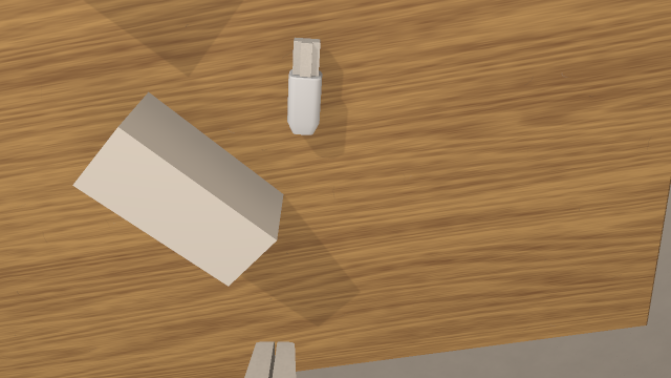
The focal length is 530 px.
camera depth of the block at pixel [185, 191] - 22.8 centimeters.
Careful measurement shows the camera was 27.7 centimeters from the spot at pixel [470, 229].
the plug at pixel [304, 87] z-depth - 22.3 centimeters.
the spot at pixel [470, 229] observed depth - 27.7 centimeters.
